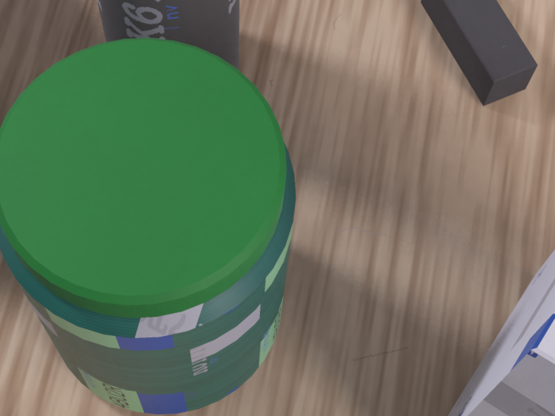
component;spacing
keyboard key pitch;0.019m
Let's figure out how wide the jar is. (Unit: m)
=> Roughly 0.08m
